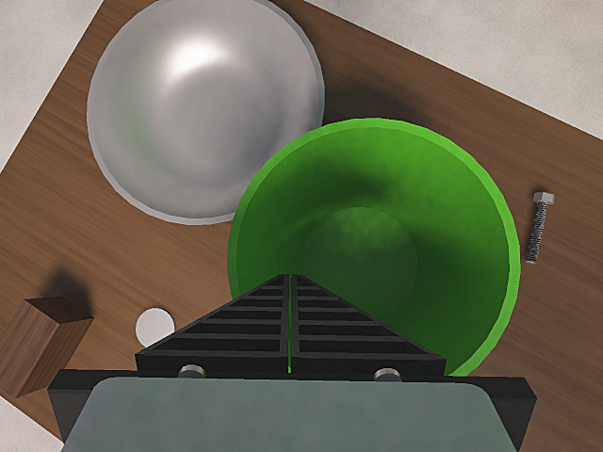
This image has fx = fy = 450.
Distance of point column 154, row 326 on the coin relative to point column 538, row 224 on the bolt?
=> 19.4 centimeters
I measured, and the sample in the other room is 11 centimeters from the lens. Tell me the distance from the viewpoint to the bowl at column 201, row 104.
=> 23.8 centimeters
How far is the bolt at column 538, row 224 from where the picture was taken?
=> 21.5 centimeters
